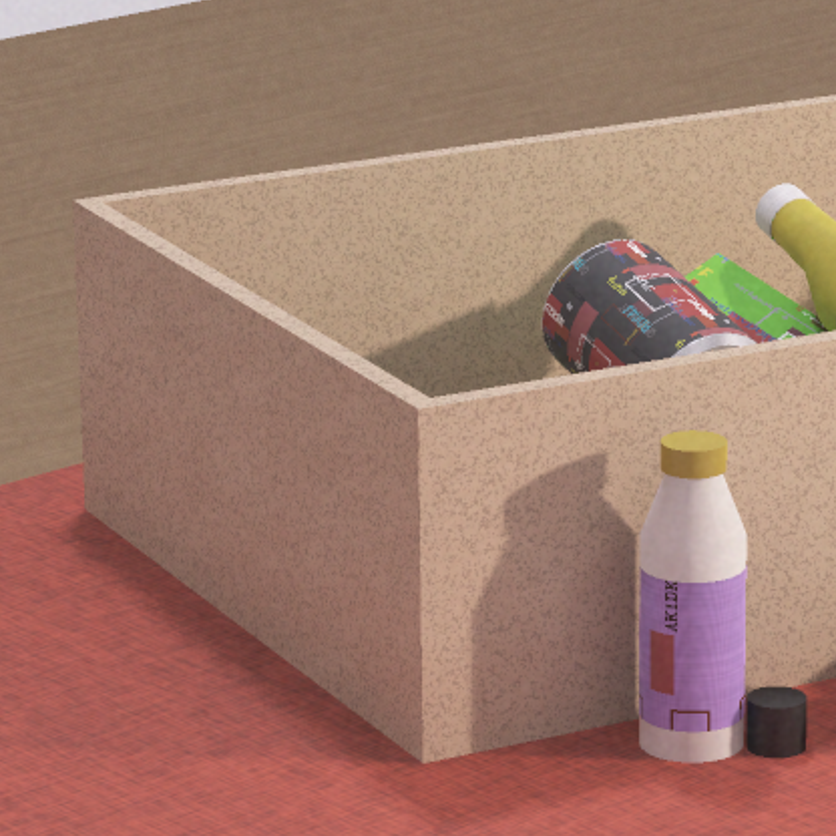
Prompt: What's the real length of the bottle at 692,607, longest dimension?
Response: 15cm

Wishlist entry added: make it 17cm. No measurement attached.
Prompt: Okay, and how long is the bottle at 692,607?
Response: 15cm

